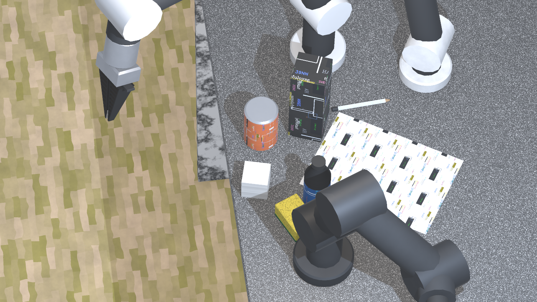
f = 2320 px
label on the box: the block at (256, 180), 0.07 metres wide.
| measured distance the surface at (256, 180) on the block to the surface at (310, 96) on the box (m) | 0.25 |
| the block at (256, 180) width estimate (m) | 0.07 |
